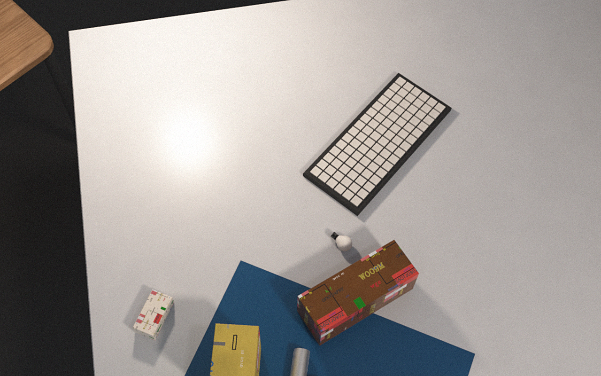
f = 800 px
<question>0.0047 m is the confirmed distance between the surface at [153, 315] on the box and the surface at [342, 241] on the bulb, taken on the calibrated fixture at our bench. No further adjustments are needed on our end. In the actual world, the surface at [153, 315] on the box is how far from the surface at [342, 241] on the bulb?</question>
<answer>I think there's been a mix-up: it looks like 0.35 m, not 0.0047 m.</answer>
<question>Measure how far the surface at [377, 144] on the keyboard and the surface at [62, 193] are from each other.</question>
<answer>1.08 m</answer>
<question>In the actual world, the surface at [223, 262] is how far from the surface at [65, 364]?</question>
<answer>0.8 m</answer>
